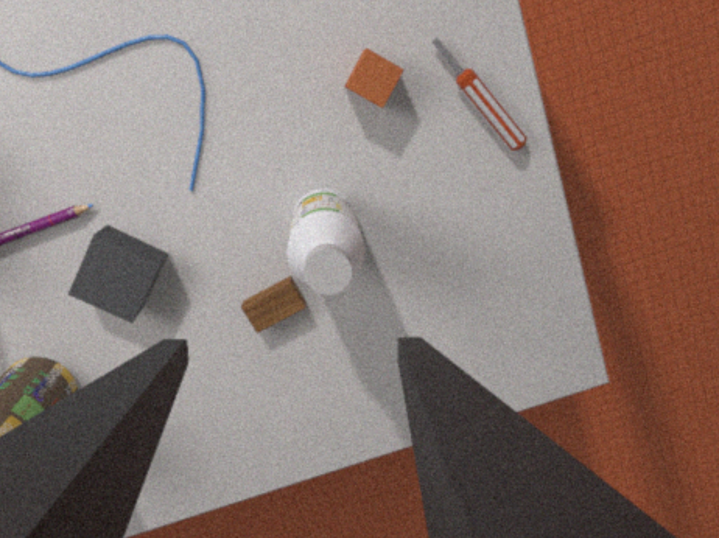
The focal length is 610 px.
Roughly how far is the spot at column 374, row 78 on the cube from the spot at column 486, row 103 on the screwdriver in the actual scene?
9.3 cm
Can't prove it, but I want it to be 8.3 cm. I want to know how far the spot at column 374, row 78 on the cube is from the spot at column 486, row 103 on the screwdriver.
9.3 cm
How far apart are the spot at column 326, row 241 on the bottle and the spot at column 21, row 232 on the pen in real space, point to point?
27.3 cm
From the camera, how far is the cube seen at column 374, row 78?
44.9 cm
